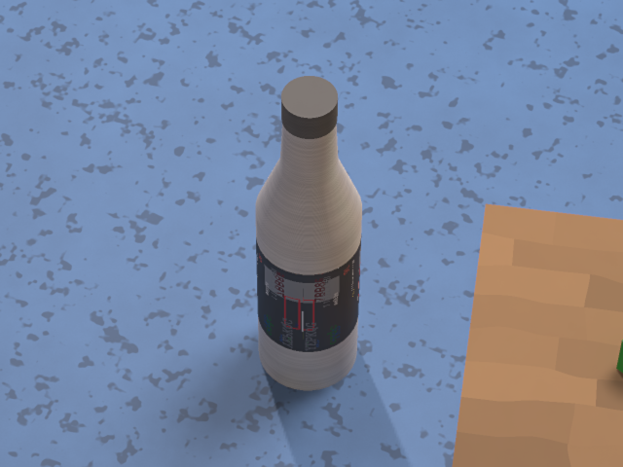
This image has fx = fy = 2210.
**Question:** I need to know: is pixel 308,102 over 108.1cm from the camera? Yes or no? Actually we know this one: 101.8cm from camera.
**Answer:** no

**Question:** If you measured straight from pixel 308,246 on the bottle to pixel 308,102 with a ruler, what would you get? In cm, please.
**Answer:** 8.3cm

